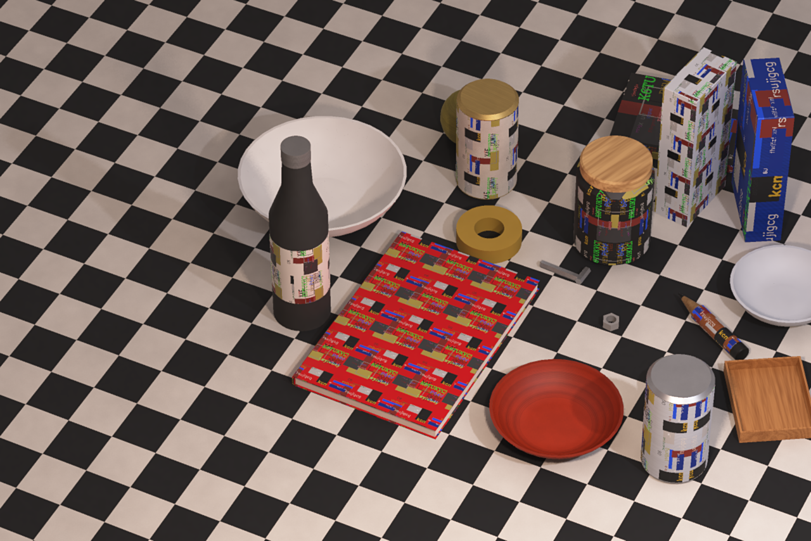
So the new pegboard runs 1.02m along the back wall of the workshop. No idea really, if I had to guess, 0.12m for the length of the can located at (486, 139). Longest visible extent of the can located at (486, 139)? around 0.13m
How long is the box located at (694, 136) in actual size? around 0.2m
